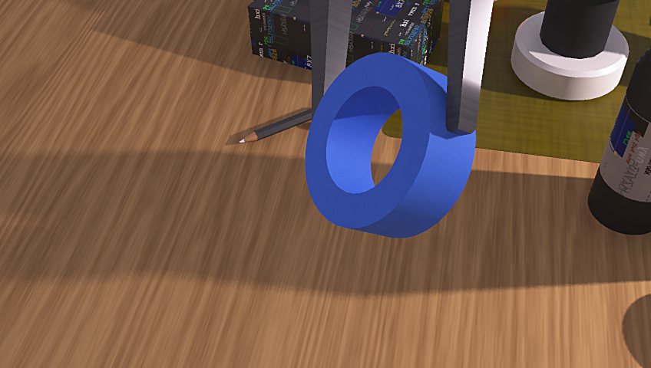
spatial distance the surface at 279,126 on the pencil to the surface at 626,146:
29.2 cm
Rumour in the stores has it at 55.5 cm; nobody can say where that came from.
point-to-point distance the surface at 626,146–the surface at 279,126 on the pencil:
29.2 cm
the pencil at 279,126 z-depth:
68.8 cm
